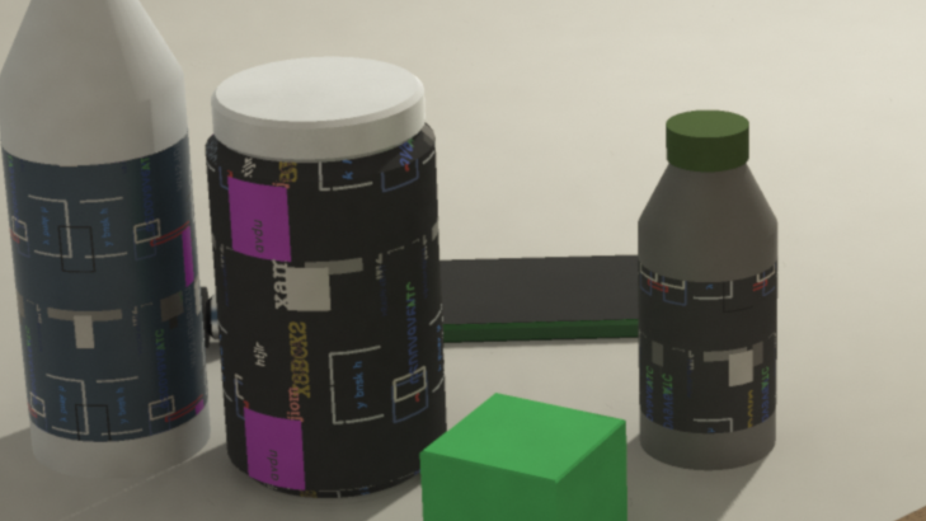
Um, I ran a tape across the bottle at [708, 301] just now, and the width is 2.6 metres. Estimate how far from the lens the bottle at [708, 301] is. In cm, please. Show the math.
2.6 metres can't be right, so I'll go by the picture.
Real size ≈ 5.0 cm
Endpoints: (638, 289), (776, 289)
Apparent size = 776 − 638 = 138 px
Focal length ≈ 2600 px
Depth = focal length × real size / apparent size = 2600 × 5.0 / 138 = 94.2 cm
